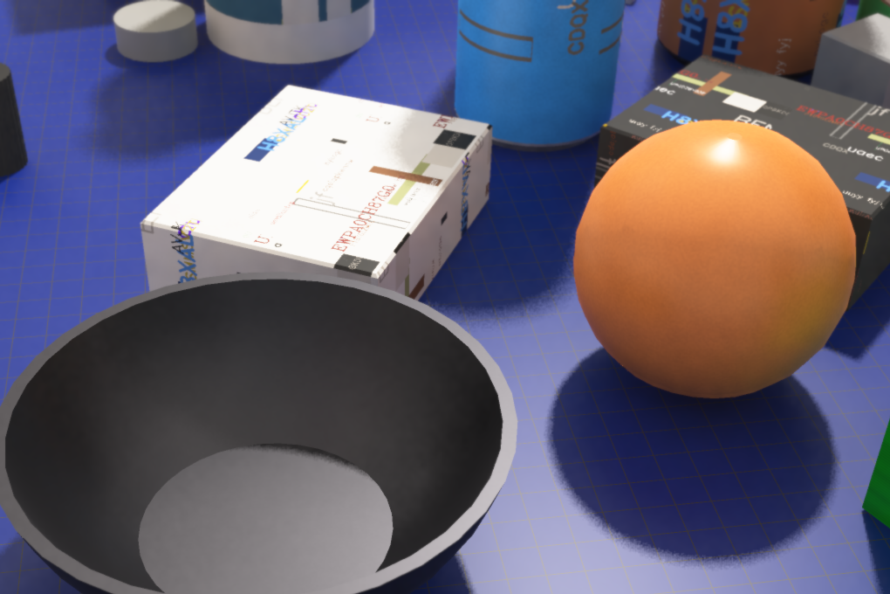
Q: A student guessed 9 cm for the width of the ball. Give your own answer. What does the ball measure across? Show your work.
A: Depth ≈ 30.4 cm
Edges: (580, 304), (848, 215)
Size in the image = √((848 - 580)² + (304 - 215)²) = 282 px
Focal length ≈ 1300 px
Actual size = depth · size in the image / focal length = 30.4 · 282 / 1300 = 6.6 cm
